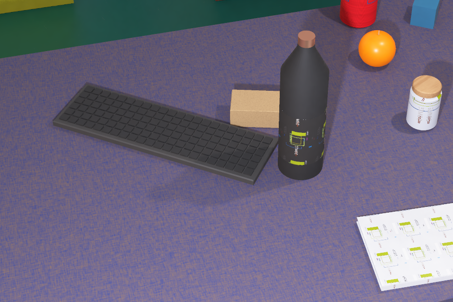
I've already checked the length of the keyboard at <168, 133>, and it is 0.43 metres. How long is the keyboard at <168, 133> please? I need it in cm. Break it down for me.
Physical size = 43.0 cm, as given
There's nothing to calculate: the length is 43.0 cm.
